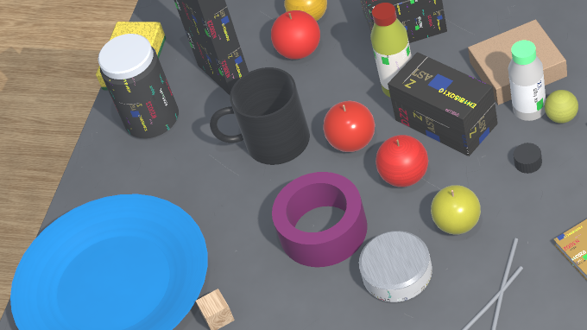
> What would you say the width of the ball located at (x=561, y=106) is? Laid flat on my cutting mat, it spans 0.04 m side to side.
0.04 m
